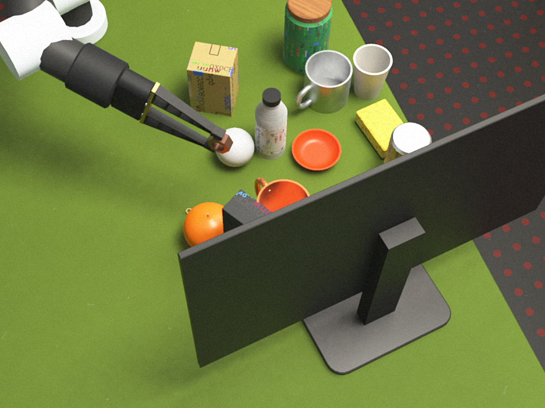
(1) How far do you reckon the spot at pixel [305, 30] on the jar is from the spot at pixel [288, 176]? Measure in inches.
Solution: 10 inches
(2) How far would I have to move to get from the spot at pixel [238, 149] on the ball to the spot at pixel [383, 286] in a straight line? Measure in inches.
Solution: 14.5 inches
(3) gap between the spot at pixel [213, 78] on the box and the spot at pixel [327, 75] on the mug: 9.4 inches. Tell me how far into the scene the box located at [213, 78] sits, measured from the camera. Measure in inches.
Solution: 55.2 inches
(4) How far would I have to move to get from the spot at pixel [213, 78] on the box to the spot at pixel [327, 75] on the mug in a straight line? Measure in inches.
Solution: 9.4 inches
